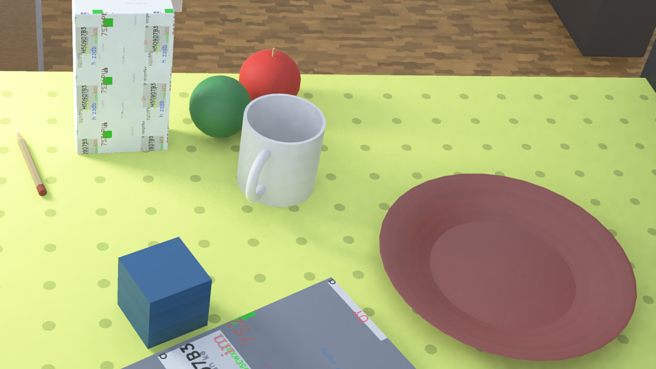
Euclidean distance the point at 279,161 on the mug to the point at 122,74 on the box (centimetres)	17.5
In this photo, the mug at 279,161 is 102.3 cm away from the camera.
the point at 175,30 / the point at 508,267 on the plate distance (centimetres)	195.8
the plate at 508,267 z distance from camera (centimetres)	103.8
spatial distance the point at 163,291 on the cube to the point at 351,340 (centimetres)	17
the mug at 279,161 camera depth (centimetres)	102.3
